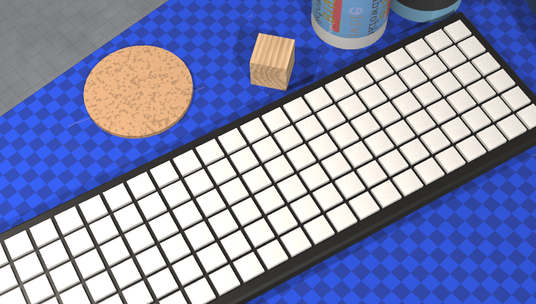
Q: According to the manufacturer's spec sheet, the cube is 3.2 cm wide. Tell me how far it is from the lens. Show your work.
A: Real size = 3.2 cm (as stated)
Opposite edges: (251, 57), (292, 65)
Size in the image = √((292 - 251)² + (65 - 57)²) = 42 px
Focal length ≈ 800 px
Distance from the camera = focal length · real size / size in the image = 800 · 3.2 / 42 = 61.0 cm
